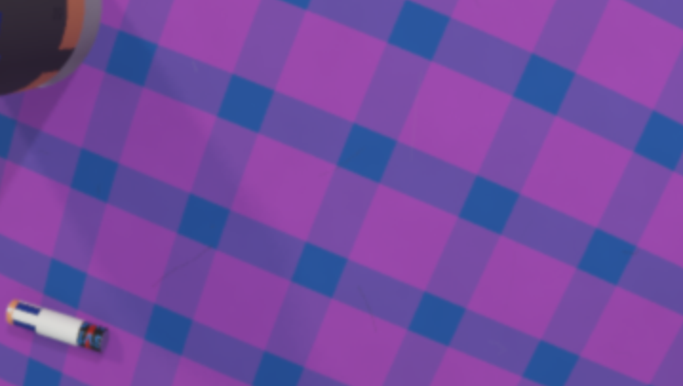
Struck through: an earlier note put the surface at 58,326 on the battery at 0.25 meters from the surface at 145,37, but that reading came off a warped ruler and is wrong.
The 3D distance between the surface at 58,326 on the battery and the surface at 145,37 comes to 0.12 meters.
